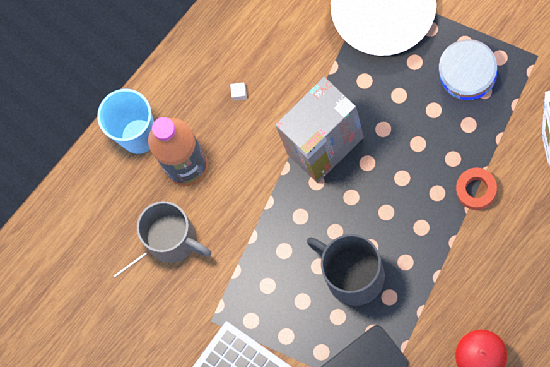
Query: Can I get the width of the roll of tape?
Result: 0.06 m
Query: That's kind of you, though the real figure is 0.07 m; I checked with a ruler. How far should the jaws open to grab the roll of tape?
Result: 0.07 m
